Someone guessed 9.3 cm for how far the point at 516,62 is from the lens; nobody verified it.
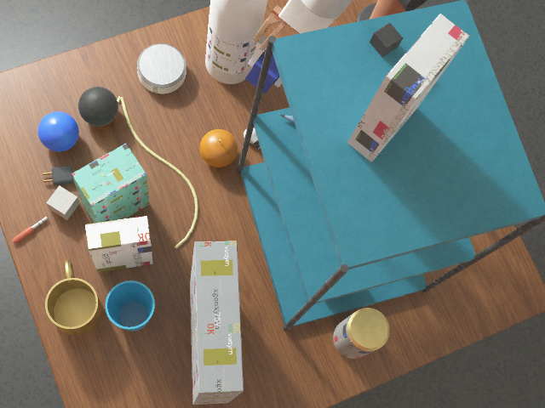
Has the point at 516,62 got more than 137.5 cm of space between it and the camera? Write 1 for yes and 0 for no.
1
